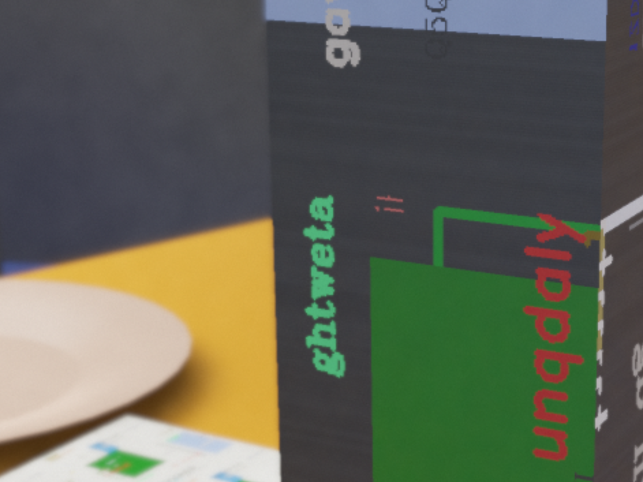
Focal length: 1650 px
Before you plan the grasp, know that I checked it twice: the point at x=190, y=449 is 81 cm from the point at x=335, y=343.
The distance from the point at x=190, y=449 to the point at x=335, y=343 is 81 cm.
